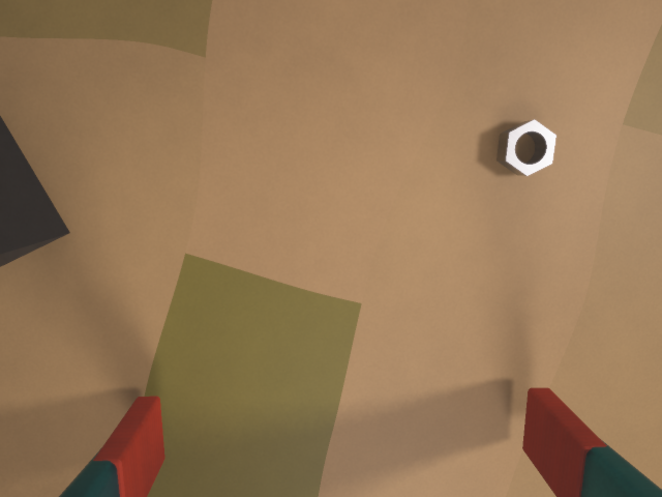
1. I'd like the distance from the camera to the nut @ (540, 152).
about 129mm
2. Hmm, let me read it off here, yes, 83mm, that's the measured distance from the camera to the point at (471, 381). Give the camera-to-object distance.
83mm
